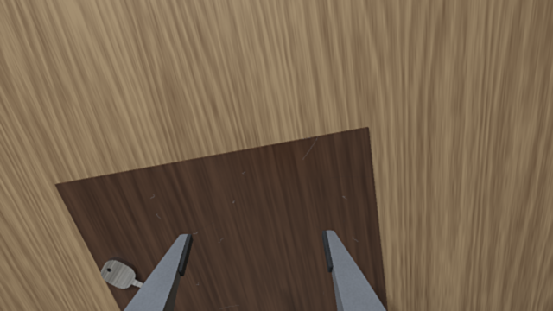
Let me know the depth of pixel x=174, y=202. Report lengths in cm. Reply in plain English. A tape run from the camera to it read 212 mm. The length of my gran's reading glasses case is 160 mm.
The range from the camera to pixel x=174, y=202 is 21.2 cm.
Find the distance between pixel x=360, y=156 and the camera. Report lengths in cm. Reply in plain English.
The range from the camera to pixel x=360, y=156 is 19.1 cm.
